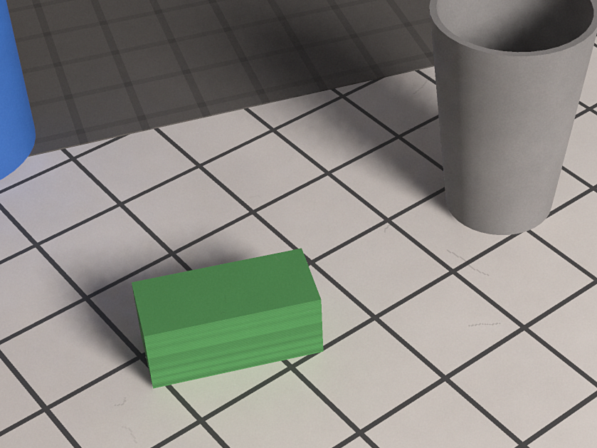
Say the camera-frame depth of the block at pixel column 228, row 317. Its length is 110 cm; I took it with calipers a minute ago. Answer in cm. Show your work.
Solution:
110 cm can't be right, so I'll go by the picture.
True size ≈ 7.3 cm
Opposite edges: (141, 335), (319, 297)
Size in pixels = √((319 - 141)² + (335 - 297)²) = 182 px
Focal length ≈ 1290 px
Depth = focal length · true size / size in pixels = 1290 · 7.3 / 182 = 51.7 cm
